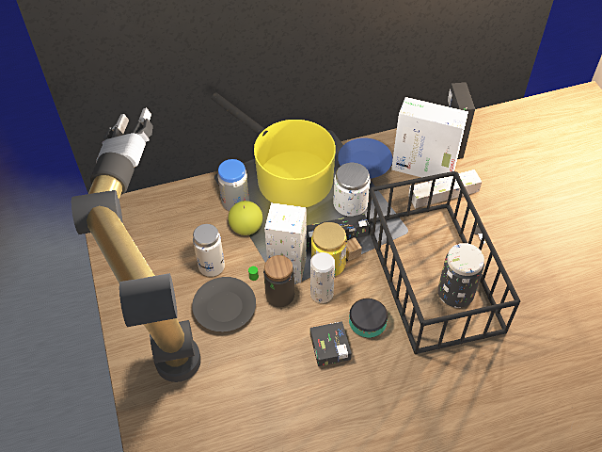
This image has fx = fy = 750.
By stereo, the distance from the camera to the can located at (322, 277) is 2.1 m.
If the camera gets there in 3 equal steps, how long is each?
0.7 m
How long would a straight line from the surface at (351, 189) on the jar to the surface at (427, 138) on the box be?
0.3 m
